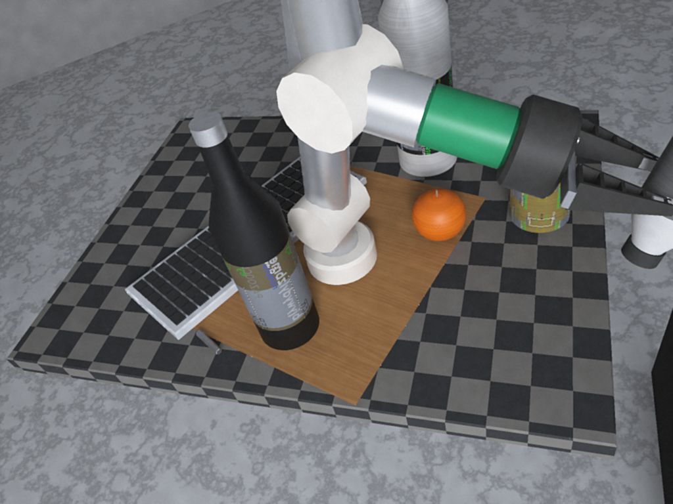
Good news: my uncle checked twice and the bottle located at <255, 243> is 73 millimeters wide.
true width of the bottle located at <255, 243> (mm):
73
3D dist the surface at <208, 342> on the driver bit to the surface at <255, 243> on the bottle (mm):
207
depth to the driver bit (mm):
729
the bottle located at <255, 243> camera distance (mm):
580
